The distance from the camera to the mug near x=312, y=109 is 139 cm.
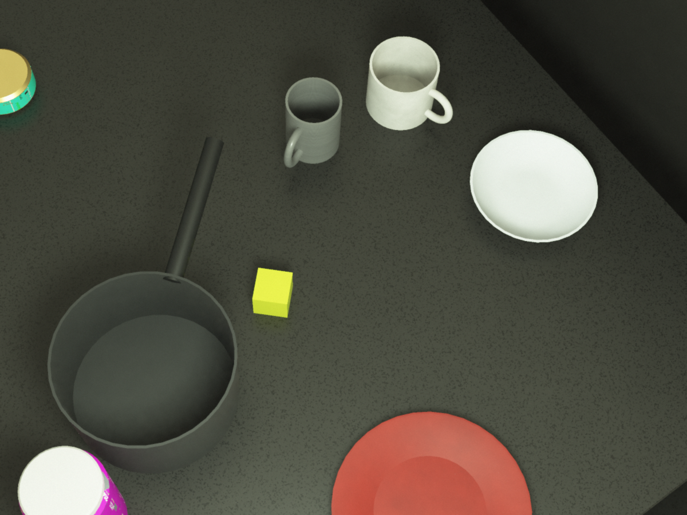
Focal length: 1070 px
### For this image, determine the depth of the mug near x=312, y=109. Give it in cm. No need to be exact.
That's given as 139 cm.

